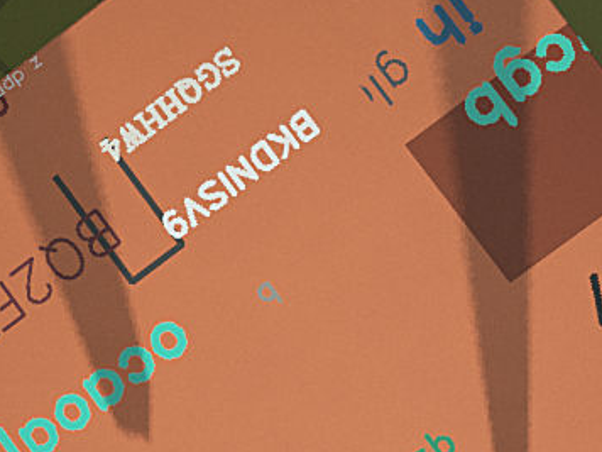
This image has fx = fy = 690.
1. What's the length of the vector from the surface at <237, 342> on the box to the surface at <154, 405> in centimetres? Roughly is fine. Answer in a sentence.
The 3D distance between the surface at <237, 342> on the box and the surface at <154, 405> comes to 2 cm.
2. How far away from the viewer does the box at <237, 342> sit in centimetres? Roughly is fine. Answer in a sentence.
The depth of the box at <237, 342> is 15 cm.
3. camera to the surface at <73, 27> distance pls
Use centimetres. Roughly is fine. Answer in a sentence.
Measured from the camera, the surface at <73, 27> is 15 cm away.
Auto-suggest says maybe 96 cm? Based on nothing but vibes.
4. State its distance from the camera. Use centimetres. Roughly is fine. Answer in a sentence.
The distance between the lens and the surface at <73, 27> is 15 cm.
